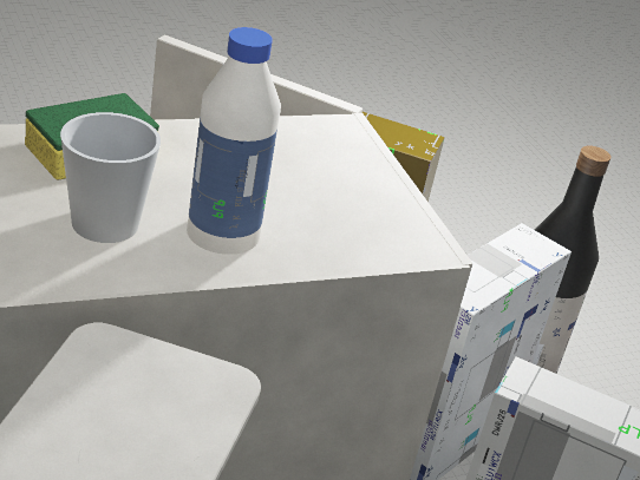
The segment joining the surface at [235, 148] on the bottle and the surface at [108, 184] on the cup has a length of 3.7 inches.
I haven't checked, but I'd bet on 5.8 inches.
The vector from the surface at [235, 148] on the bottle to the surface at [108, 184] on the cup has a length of 3.7 inches.
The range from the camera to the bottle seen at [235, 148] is 31.8 inches.
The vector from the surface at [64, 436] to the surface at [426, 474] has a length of 19.8 inches.
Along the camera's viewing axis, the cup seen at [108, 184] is 31.9 inches out.
